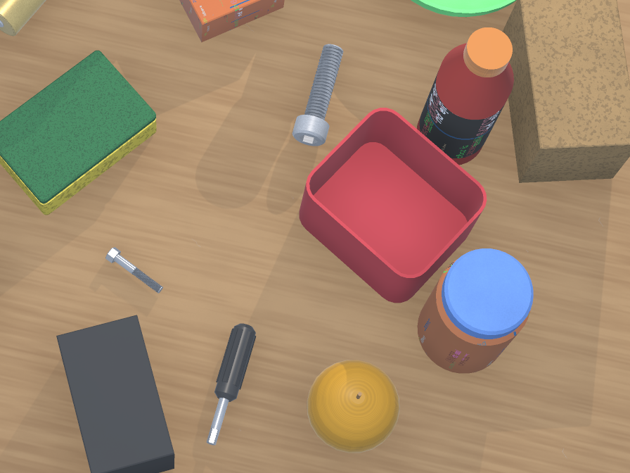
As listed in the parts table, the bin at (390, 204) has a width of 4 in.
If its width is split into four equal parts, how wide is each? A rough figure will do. 1 in
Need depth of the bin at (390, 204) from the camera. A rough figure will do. 41 in
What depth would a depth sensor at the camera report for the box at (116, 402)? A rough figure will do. 37 in
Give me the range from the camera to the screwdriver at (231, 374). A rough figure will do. 39 in
